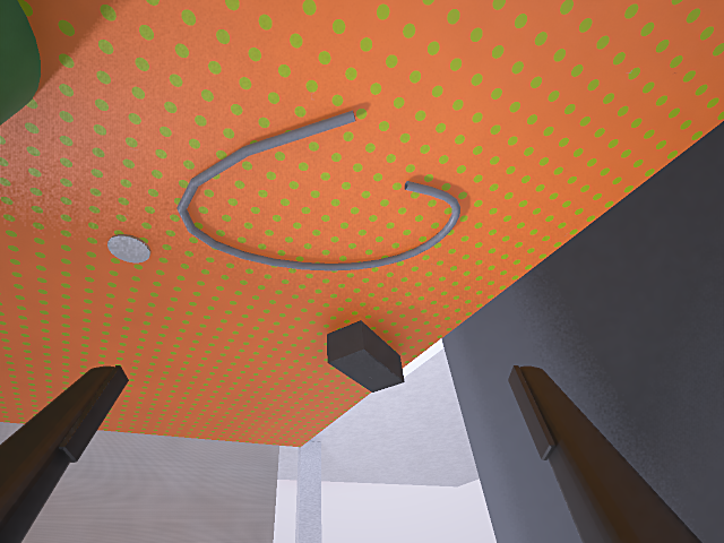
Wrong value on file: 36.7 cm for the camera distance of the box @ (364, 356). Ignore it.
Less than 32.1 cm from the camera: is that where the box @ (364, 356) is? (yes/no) Yes
